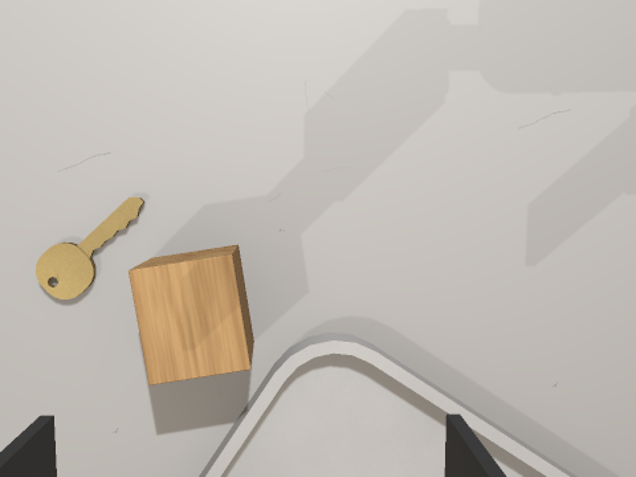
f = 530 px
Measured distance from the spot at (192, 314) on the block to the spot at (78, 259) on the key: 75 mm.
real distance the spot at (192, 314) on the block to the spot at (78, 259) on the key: 75 mm
